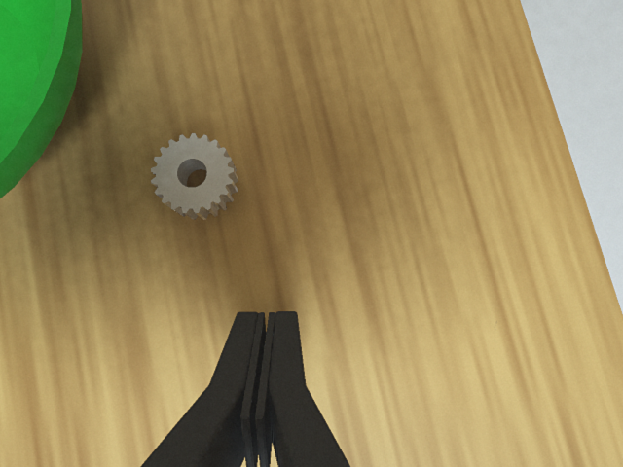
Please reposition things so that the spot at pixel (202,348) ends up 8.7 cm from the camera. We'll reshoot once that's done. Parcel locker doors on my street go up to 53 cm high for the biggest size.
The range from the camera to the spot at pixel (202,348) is 10.5 cm.
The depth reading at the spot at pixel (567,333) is 11.1 cm.
